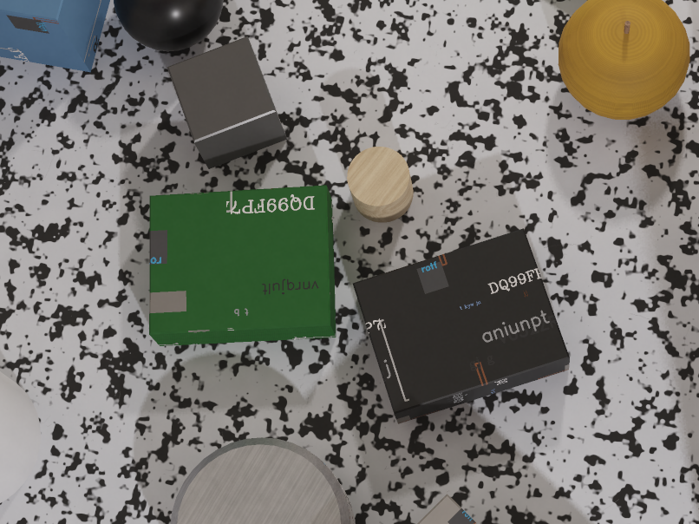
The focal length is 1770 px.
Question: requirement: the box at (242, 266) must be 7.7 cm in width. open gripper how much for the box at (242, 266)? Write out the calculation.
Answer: Depth ≈ 86.4 cm
Opposite edges: (149, 270), (333, 261)
Size in pixels = √((333 − 149)² + (270 − 261)²) = 184 px
Physical size = depth × size in pixels ÷ focal length = 86.4 × 184 ÷ 1770 = 9.0 cm
